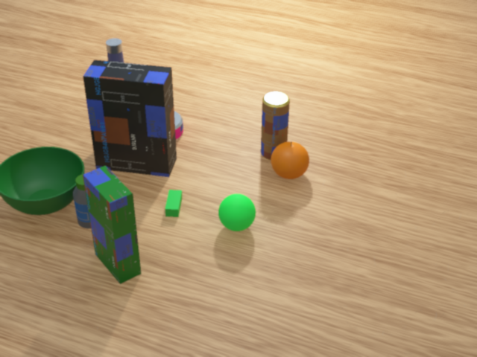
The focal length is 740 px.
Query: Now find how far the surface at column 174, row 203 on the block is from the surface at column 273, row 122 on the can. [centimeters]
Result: 25.2
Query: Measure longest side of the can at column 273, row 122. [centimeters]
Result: 11.8
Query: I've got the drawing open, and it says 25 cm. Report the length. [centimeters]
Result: 25
